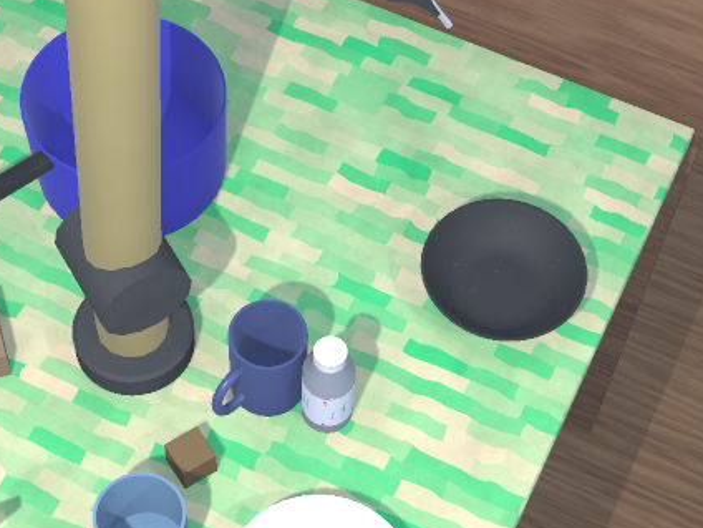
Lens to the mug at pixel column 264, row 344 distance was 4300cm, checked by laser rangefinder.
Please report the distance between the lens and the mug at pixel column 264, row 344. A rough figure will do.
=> Roughly 153cm. The 4300cm figure must have the wrong number or unit.
